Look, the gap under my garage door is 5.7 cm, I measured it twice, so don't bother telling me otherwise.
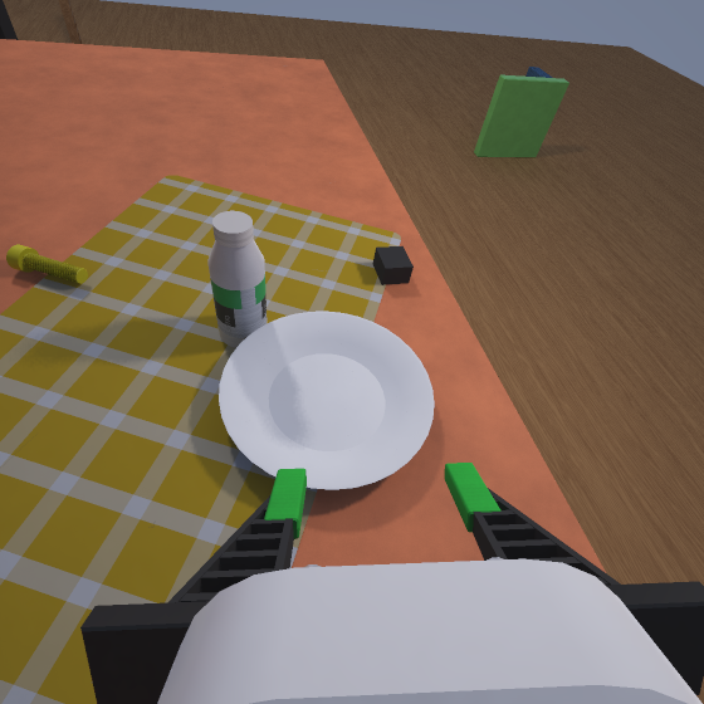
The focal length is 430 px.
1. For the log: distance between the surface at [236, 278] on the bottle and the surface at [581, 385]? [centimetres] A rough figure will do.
141
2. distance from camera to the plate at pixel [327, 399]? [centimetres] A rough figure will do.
38
